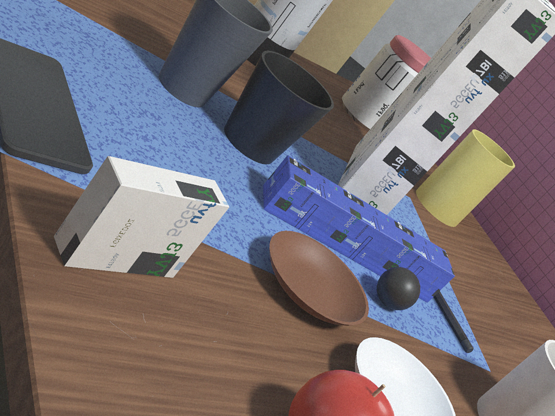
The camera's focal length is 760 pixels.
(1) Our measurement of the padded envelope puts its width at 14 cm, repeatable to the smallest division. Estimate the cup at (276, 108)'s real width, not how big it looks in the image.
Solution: Something like 7.4 cm.
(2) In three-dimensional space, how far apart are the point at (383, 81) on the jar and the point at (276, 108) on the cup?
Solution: The distance is about 34.6 cm.
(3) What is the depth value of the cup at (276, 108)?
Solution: 72.4 cm, roughly.
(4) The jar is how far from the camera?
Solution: Estimated at 102.9 cm.
